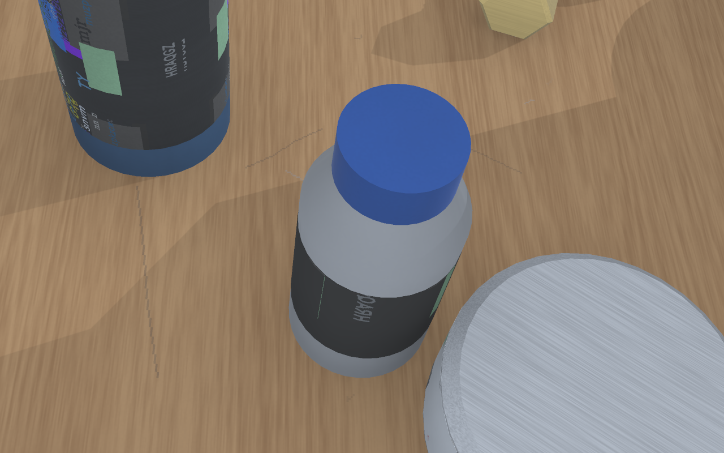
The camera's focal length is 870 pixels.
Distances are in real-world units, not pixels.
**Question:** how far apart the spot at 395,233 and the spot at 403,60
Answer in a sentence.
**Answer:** The distance is about 14.1 cm.

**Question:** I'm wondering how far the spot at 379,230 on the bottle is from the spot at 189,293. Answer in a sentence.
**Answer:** It comes to 9 cm.

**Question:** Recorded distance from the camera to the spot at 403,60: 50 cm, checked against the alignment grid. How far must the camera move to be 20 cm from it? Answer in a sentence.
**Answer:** That would be 30 cm.

